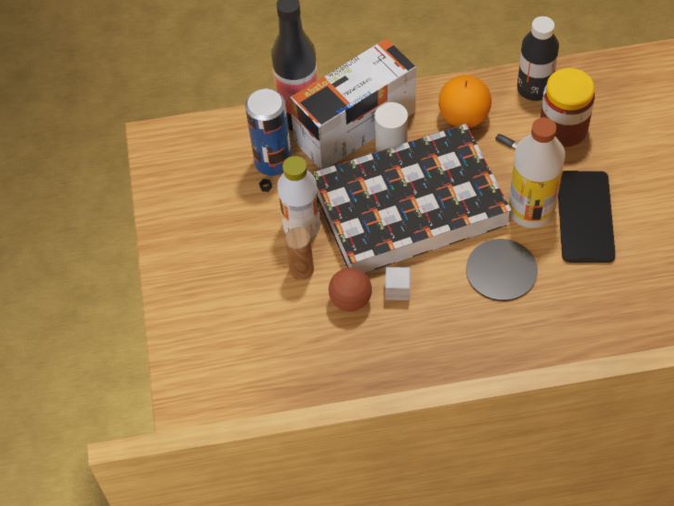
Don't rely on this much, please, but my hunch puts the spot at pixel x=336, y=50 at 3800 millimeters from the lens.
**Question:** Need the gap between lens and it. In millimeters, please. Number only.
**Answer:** 2916

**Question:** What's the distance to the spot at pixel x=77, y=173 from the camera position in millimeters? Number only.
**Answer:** 2763

